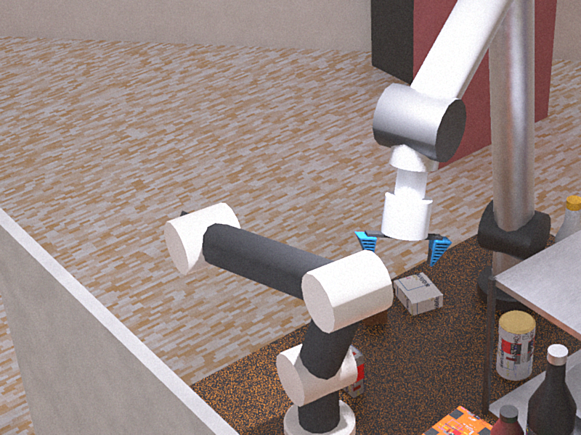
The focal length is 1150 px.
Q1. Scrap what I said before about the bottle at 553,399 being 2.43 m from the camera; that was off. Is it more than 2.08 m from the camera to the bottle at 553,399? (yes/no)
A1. No.

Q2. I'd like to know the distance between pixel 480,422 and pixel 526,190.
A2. Around 0.47 m.

